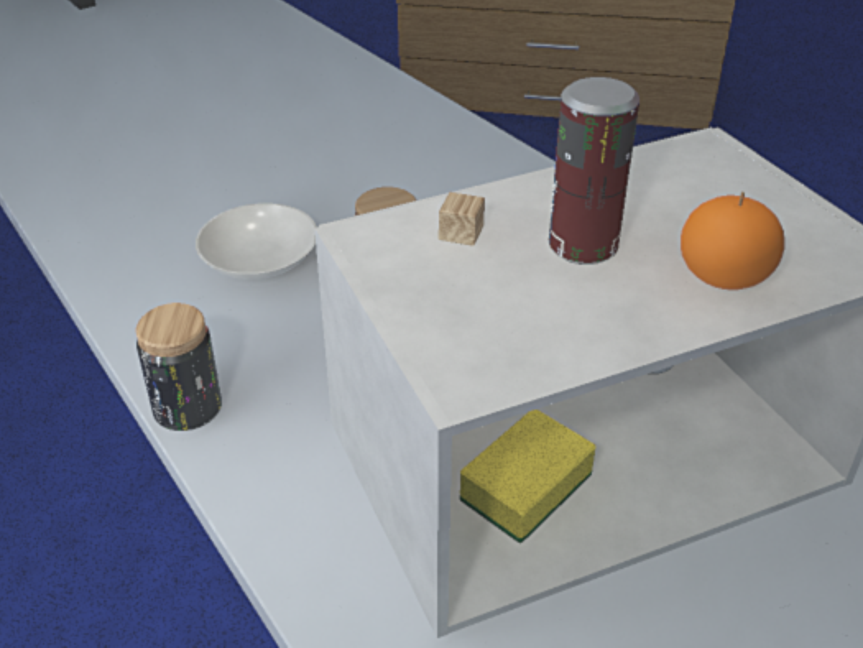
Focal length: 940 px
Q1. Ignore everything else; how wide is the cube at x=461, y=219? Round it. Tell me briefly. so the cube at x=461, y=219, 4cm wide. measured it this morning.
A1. Based on your figure, 4cm.

